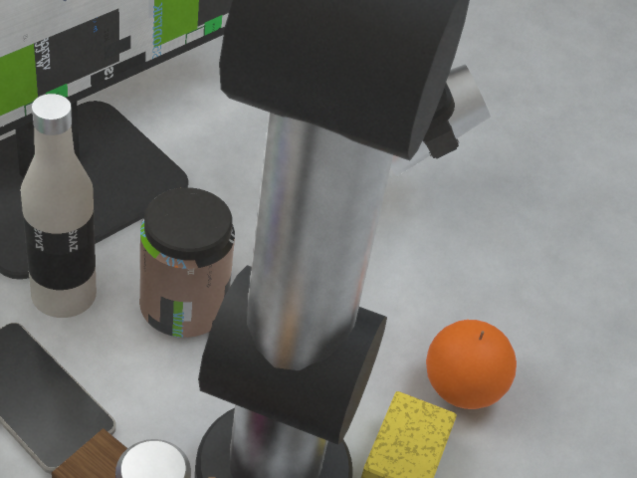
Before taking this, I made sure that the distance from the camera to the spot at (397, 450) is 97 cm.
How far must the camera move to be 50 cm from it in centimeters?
47 cm
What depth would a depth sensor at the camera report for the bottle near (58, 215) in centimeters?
96.9 cm
